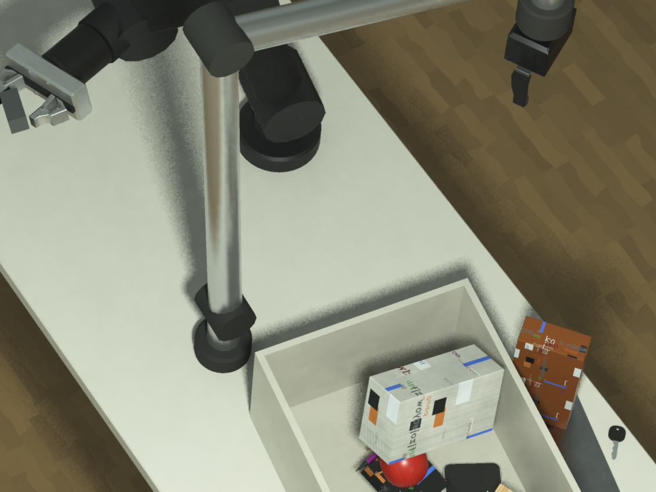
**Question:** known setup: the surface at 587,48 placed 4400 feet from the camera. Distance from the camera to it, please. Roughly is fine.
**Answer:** Roughly 17 feet. The 4400 feet figure must have the wrong number or unit.

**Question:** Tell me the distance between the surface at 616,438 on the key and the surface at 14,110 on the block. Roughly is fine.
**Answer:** Roughly 3 feet.

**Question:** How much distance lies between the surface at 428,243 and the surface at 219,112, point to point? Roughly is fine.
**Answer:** Roughly 2 feet.

